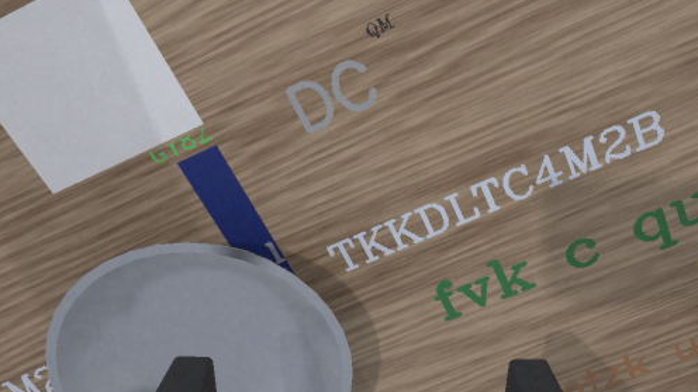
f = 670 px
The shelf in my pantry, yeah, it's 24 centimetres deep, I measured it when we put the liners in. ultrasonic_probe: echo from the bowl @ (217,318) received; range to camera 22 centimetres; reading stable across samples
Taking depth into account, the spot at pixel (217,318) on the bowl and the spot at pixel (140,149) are 6 centimetres apart.
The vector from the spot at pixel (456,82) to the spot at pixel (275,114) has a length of 5 centimetres.
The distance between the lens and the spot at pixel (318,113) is 19 centimetres.
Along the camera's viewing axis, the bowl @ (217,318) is 22 centimetres out.
